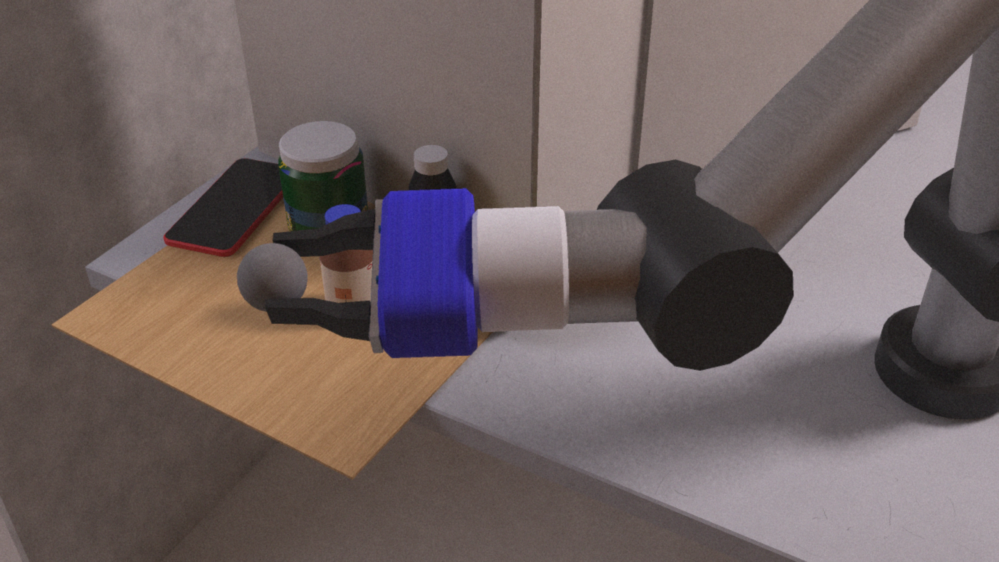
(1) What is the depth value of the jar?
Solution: About 96.9 centimeters.
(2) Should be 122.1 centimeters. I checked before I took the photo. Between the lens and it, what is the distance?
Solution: You said it's 122.1 centimeters.
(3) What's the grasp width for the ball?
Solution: 4.8 centimeters wide.
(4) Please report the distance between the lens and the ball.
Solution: The depth is 74.4 centimeters.
